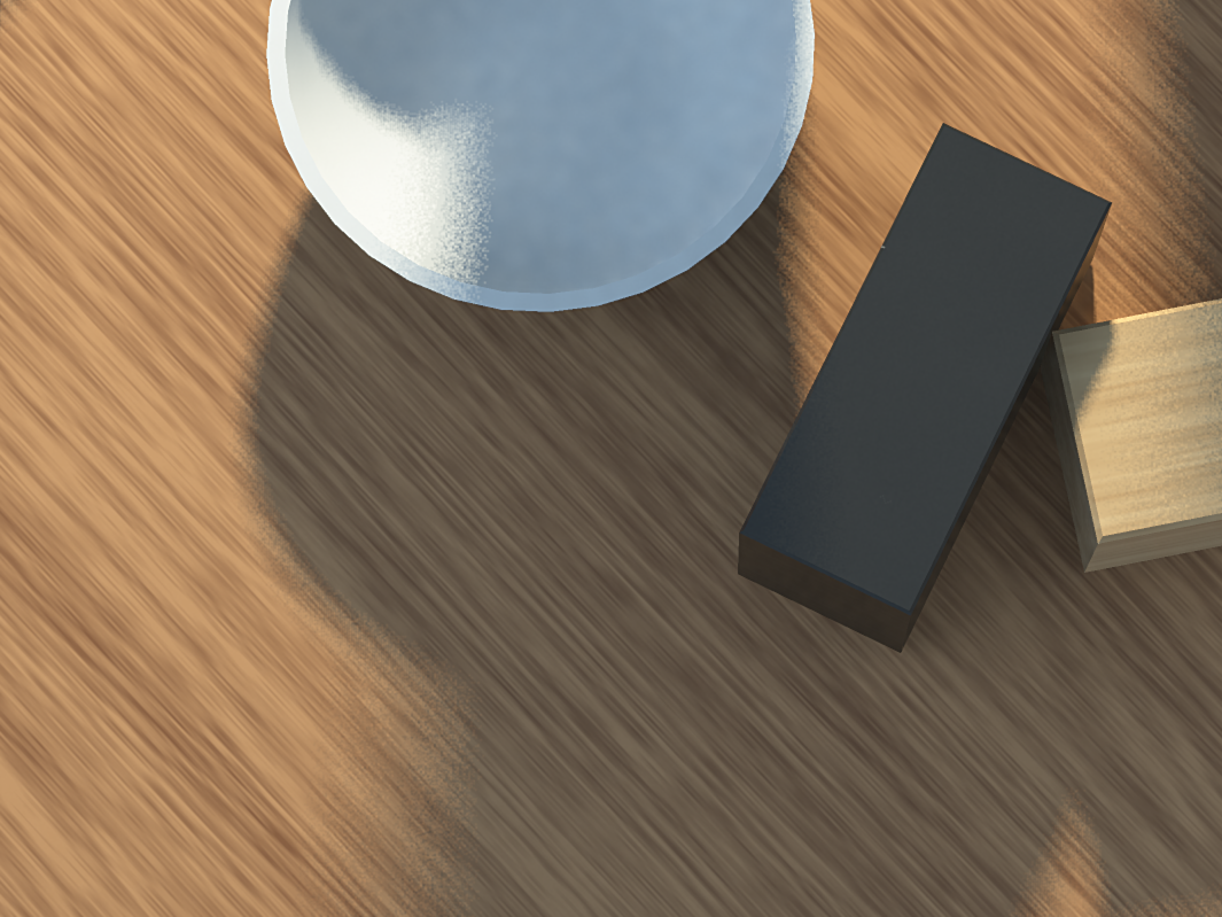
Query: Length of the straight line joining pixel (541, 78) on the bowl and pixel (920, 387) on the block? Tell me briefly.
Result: Around 95 millimetres, point to point.
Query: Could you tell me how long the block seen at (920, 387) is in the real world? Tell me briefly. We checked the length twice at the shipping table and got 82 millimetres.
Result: 82 millimetres.
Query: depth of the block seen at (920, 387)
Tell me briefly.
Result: 747 millimetres.
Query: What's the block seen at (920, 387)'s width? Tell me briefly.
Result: 31 millimetres wide.
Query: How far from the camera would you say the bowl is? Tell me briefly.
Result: Depth: 796 millimetres.
